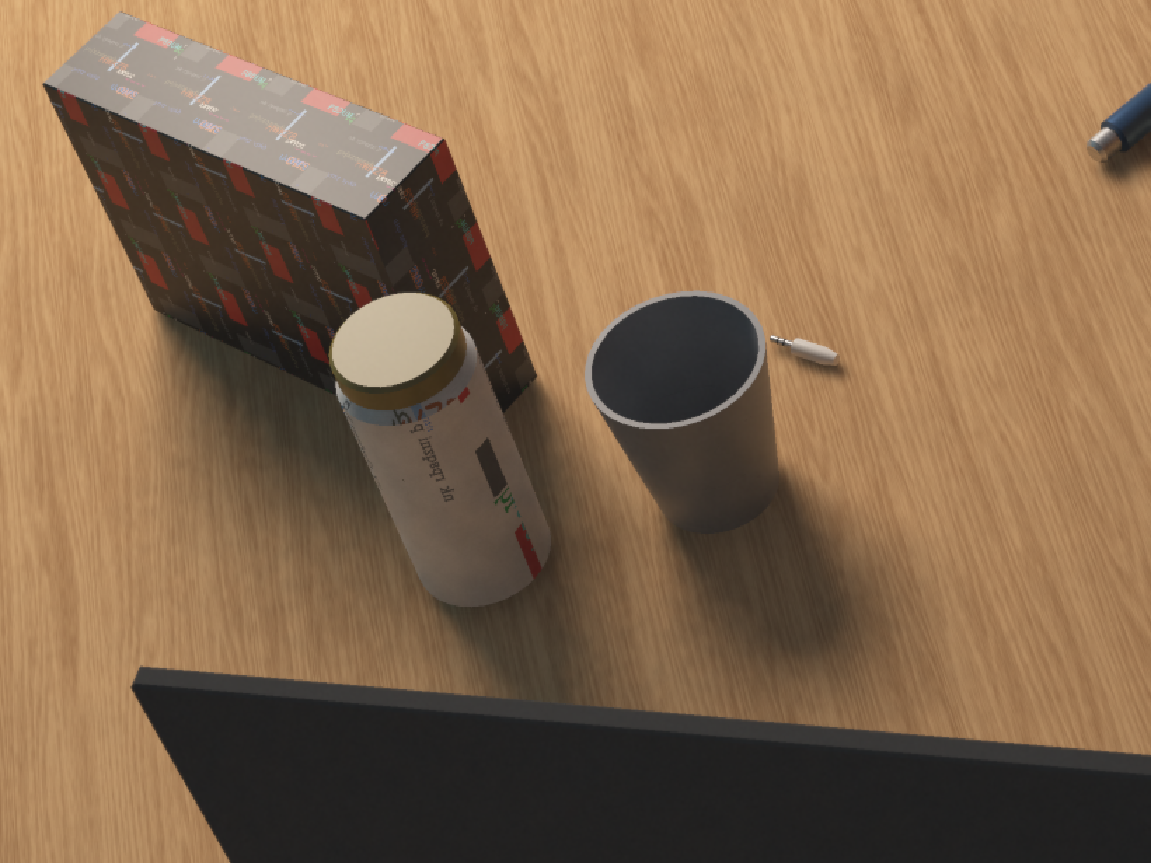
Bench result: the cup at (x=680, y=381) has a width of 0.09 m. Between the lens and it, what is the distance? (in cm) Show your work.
Actual size ≈ 9.0 cm (from the question)
Opposite edges: (627, 454), (767, 366)
Size in pixels = sqrt((767 - 627)^2 + (454 - 366)^2) = 165 px
Focal length ≈ 3360 px
Depth = focal length * actual size / size in pixels = 3360 * 9.0 / 165 = 183.3 cm
